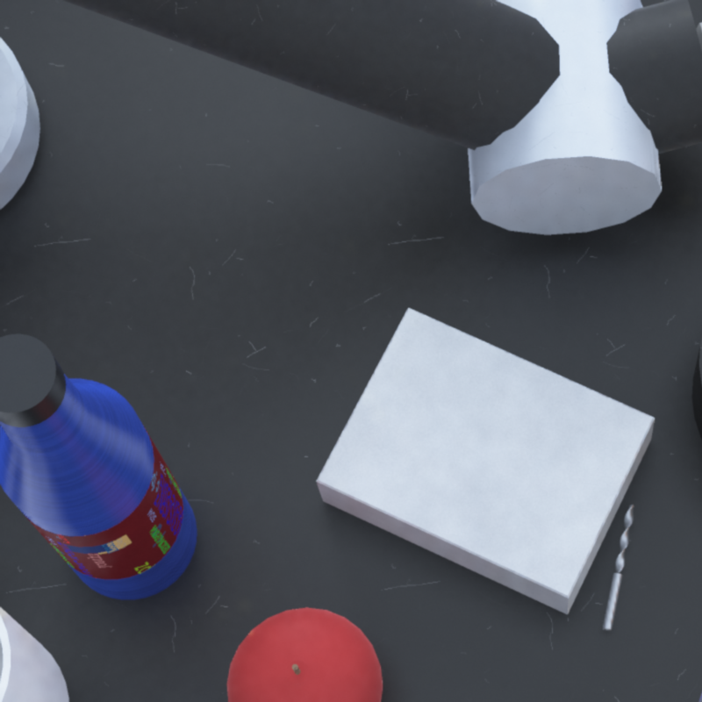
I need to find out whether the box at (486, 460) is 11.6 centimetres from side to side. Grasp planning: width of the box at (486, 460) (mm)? The box at (486, 460) measures 128 mm across.
